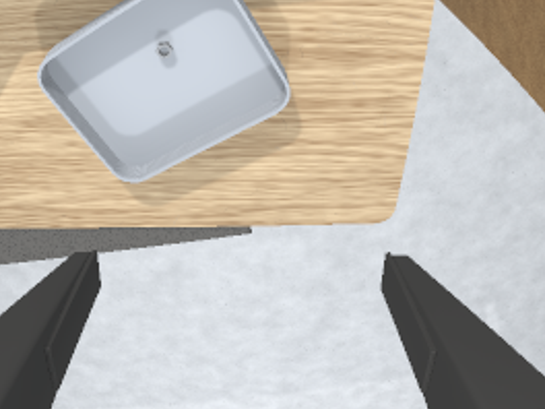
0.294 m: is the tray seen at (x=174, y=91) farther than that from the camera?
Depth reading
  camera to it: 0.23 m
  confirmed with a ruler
no
